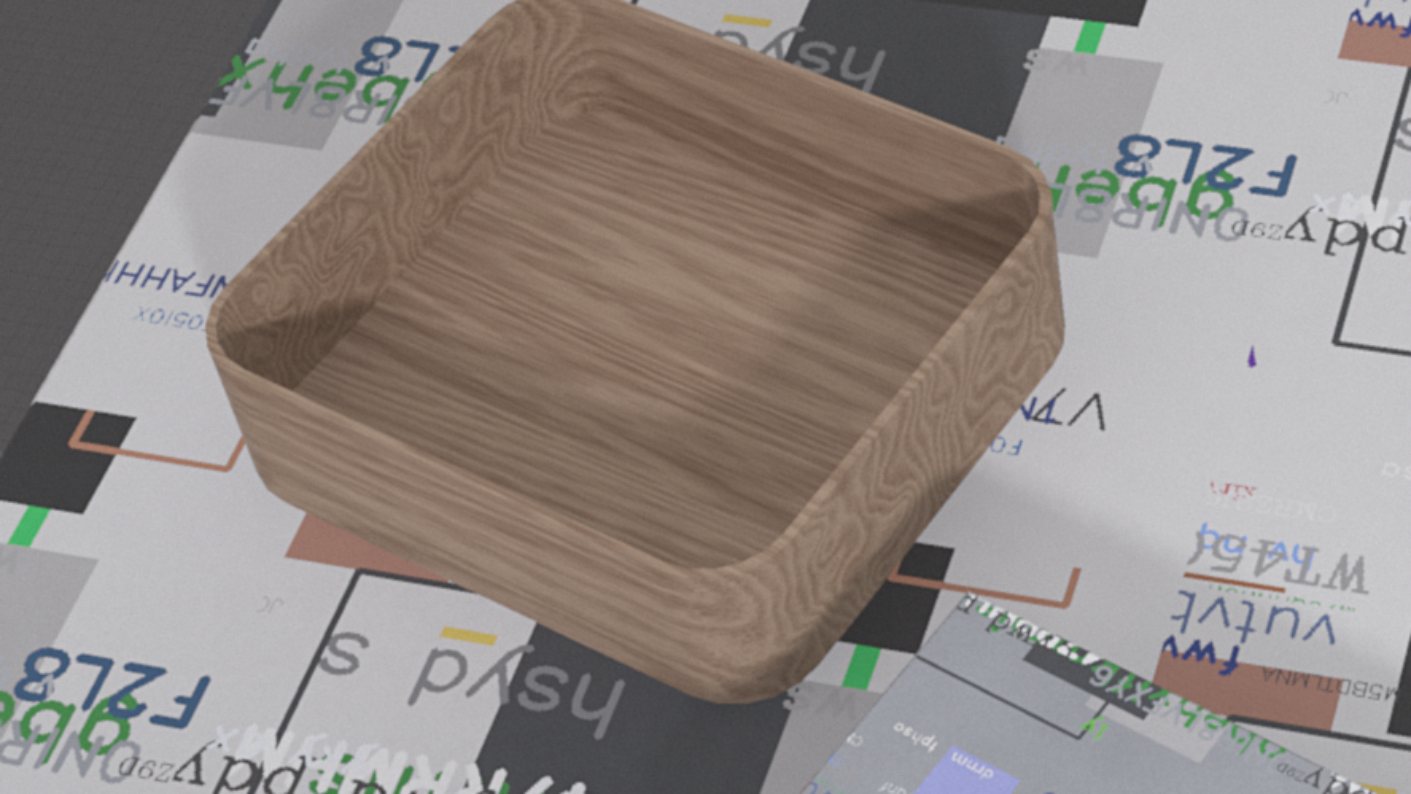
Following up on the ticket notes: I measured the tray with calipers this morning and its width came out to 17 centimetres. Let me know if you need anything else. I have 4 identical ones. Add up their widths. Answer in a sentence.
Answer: That would be 68 centimetres.
